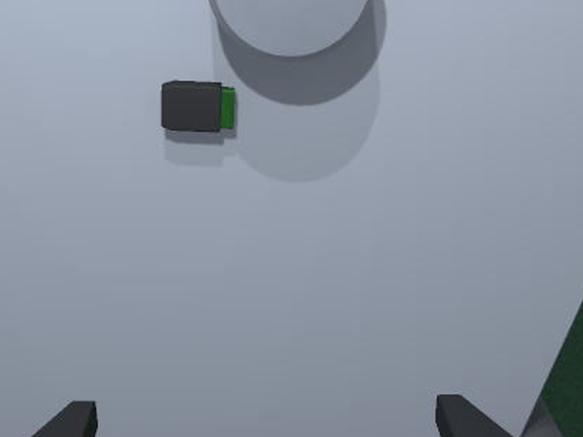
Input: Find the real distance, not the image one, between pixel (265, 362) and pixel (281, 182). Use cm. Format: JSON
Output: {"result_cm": 12.5}
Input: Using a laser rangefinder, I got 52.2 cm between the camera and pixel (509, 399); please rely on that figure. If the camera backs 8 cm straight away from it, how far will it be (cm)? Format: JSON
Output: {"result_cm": 60.2}
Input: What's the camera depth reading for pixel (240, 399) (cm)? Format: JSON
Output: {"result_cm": 51.3}
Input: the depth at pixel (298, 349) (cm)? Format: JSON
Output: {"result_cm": 49.9}
